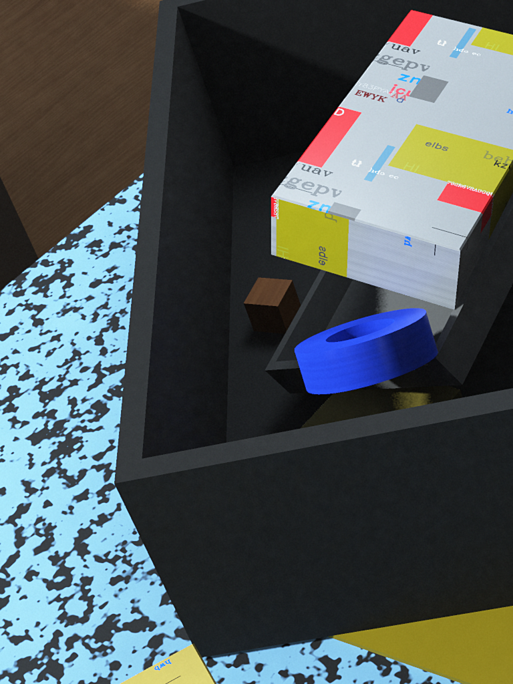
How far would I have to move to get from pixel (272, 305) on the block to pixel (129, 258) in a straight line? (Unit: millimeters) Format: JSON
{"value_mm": 142}
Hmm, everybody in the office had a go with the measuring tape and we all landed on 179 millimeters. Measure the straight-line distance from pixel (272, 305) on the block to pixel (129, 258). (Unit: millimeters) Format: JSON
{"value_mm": 179}
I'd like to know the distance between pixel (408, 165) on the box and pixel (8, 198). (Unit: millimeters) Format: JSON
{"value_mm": 1807}
